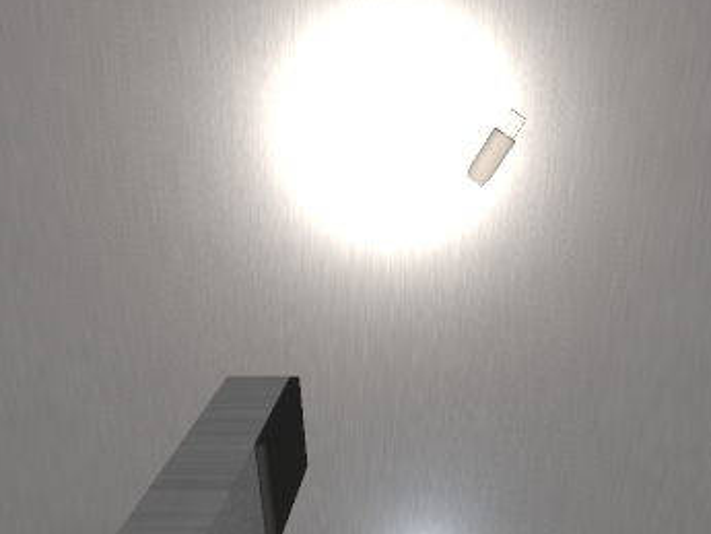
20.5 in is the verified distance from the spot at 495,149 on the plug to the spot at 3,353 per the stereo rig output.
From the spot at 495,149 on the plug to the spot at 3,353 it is 20.5 in.
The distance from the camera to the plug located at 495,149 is 21.6 in.
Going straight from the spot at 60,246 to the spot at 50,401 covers 6.6 in.
